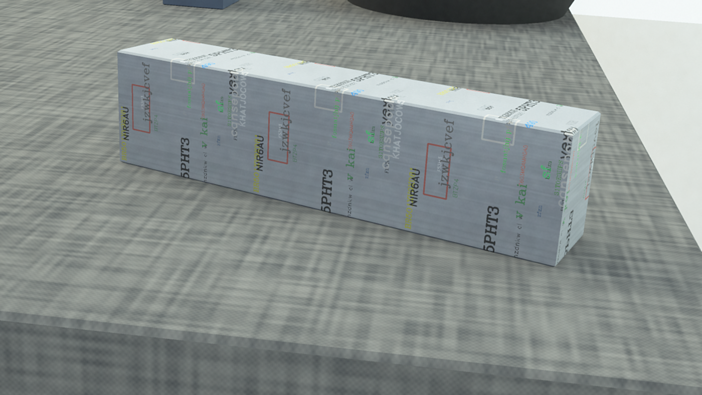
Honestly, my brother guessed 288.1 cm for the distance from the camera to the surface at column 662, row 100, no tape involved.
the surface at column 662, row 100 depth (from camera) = 343.4 cm
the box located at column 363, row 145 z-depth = 36.2 cm
